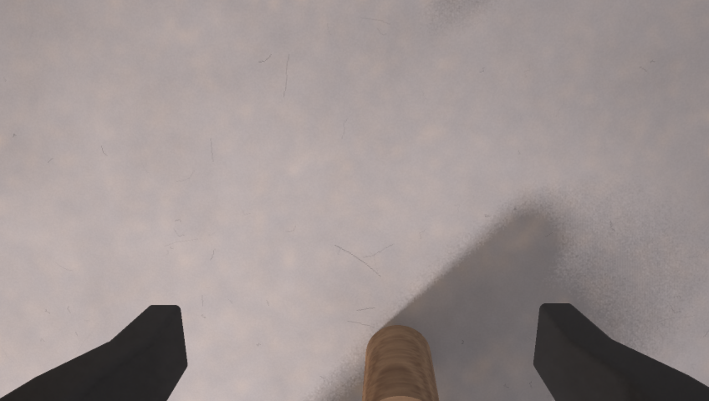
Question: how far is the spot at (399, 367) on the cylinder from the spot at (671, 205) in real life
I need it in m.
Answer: approximately 0.13 m

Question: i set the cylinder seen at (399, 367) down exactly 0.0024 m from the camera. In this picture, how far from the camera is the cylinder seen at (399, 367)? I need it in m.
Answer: Roughly 0.17 m. The 0.0024 m figure must have the wrong number or unit.

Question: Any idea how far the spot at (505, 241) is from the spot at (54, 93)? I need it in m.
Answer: approximately 0.2 m

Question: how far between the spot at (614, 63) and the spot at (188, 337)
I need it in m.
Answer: approximately 0.22 m

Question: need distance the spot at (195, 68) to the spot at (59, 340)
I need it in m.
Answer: approximately 0.15 m

